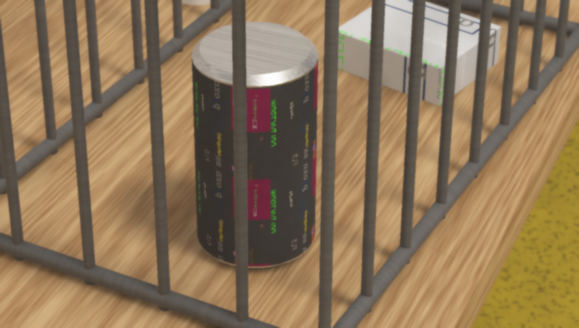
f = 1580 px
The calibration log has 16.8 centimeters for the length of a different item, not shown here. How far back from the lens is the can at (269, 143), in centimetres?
approx. 81.5 centimeters
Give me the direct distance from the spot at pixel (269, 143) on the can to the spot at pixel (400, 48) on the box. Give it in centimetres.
approx. 22.6 centimeters
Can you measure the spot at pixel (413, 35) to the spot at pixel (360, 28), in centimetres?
approx. 25 centimeters
